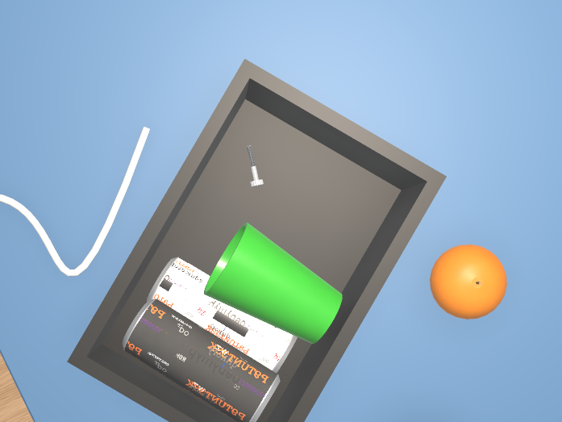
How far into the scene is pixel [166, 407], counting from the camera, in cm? 83.9cm
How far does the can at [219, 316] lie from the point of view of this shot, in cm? 87.6cm
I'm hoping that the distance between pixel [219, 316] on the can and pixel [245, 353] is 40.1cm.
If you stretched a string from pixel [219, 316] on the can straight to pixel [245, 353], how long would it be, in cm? 4cm
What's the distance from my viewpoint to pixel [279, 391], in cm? 96.2cm
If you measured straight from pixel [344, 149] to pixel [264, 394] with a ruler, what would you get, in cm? 24.5cm
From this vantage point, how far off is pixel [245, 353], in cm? 88cm
